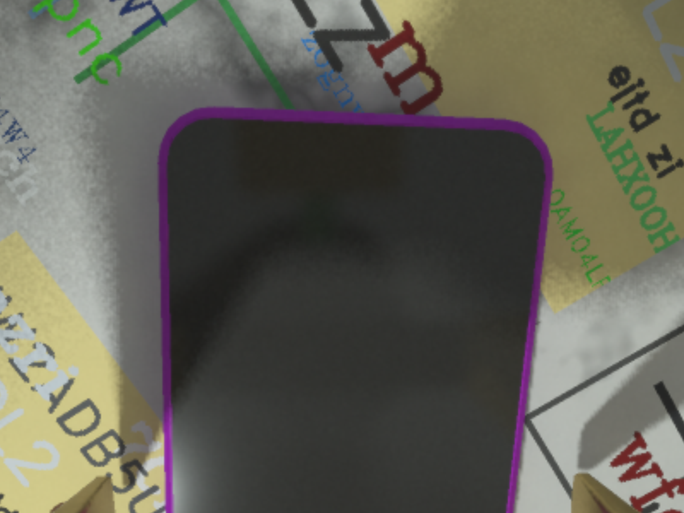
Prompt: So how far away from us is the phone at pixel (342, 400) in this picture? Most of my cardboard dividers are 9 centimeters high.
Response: 11.7 centimeters.

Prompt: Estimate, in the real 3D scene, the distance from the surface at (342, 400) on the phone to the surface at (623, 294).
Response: 5.9 centimeters.

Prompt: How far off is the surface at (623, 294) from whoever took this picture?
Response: 12.4 centimeters.

